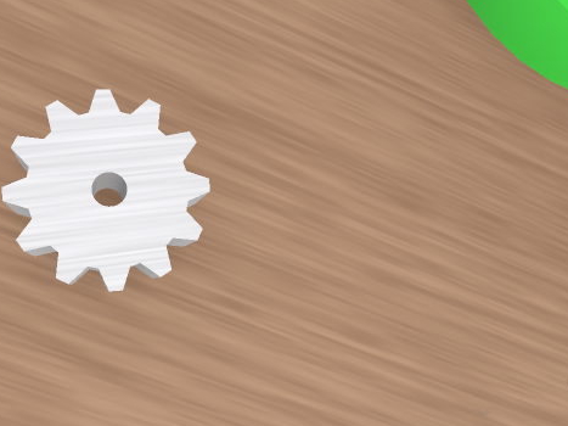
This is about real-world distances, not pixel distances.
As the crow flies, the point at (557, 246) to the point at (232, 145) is 8.9 cm.
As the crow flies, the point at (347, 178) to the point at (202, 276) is 4.3 cm.
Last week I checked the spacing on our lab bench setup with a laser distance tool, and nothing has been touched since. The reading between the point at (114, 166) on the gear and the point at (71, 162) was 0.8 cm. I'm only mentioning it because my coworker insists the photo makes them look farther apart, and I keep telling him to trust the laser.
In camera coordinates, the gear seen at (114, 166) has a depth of 12.6 cm.
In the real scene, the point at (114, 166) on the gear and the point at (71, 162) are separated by 0.8 cm, point to point.
